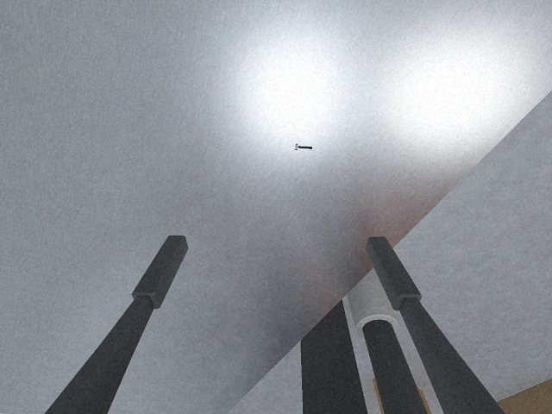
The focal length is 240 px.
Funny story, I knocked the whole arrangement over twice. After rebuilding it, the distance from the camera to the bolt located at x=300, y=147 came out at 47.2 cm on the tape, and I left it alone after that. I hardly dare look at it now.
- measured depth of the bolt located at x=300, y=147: 47.2 cm
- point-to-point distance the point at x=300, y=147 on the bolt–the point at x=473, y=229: 184 cm
